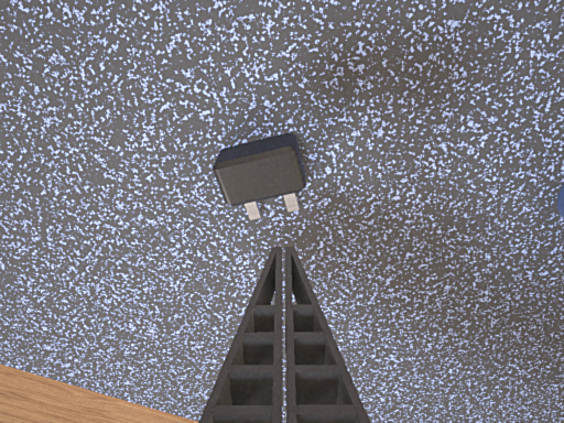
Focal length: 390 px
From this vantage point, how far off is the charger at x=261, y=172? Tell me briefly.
Around 0.192 m.
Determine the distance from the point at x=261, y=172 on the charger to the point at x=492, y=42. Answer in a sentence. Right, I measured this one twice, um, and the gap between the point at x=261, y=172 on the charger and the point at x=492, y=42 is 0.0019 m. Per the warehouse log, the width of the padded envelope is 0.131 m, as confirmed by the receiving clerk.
It looks closer to 0.124 m, so I'd double-check that 0.0019 m.
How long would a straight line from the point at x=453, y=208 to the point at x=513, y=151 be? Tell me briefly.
Looks like 0.043 m.
